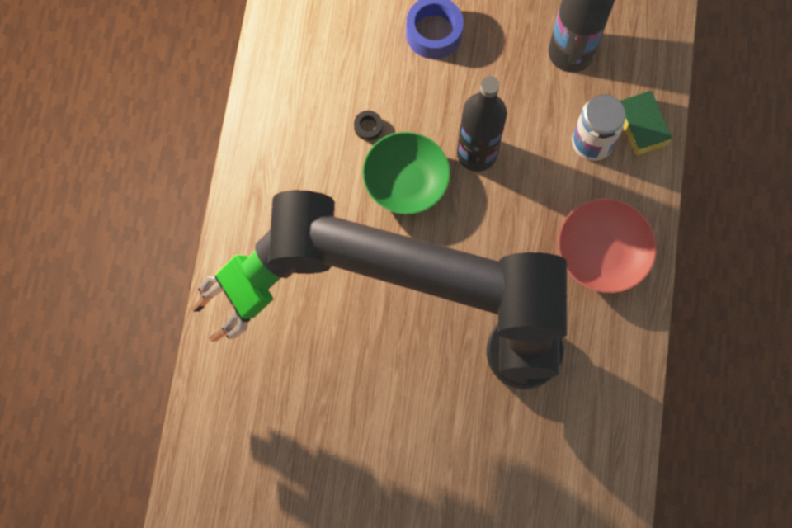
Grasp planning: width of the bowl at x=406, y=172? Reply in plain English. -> For the bowl at x=406, y=172, the width is 0.16 m.
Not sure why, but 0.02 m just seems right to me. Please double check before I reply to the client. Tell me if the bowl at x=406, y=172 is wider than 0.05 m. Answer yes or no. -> yes
